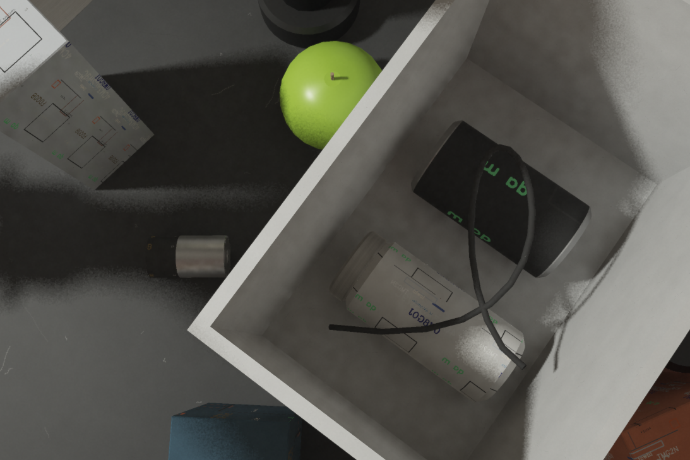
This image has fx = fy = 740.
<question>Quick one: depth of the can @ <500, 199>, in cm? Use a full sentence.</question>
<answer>The z-distance from the camera to the can @ <500, 199> is 53.6cm.</answer>
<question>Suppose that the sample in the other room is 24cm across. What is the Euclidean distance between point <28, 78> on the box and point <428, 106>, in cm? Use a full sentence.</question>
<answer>As the crow flies, point <28, 78> on the box to point <428, 106> is 30.5cm.</answer>
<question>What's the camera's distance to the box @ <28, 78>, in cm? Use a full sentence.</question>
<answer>Relative to the camera, the box @ <28, 78> sits at a depth of 42.6cm.</answer>
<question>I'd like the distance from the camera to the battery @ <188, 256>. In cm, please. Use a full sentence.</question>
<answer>The battery @ <188, 256> has a depth from the camera of 56.7cm.</answer>
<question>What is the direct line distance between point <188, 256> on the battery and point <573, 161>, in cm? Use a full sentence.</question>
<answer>Measured in 3D, the distance from point <188, 256> on the battery to point <573, 161> is 31.6cm.</answer>
